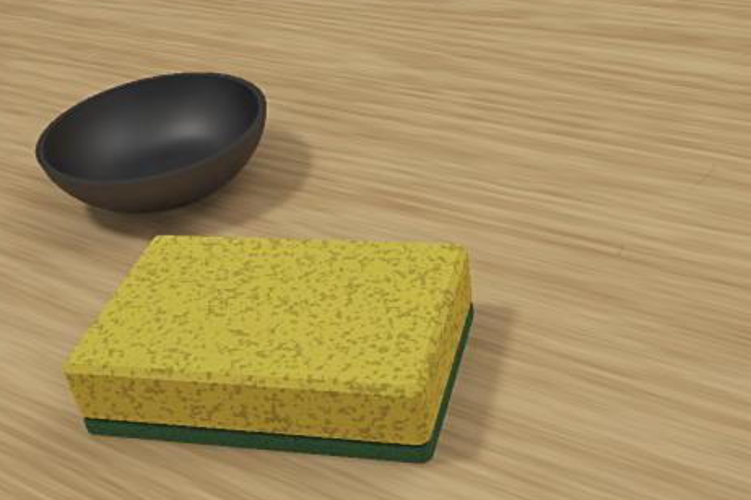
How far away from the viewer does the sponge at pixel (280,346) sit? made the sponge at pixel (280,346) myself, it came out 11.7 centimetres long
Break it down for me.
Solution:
Actual span ≈ 11.7 cm (from the question)
Edge pixels: (94, 323), (460, 355)
Span in pixels = √((460 − 94)² + (355 − 323)²) = 367 px
Focal length ≈ 1080 px
Depth = focal length × actual span ÷ span in pixels = 1080 × 11.7 ÷ 367 = 34.4 cm
